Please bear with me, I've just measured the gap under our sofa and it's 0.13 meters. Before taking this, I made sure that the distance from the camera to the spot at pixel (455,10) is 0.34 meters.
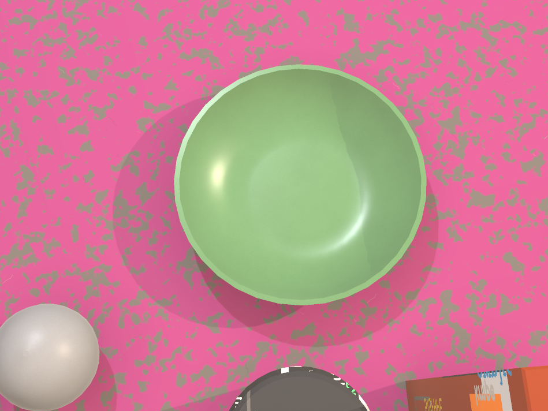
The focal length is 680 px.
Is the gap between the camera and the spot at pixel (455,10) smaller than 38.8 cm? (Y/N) Y
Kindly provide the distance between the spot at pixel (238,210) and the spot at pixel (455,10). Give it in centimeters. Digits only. 14.9
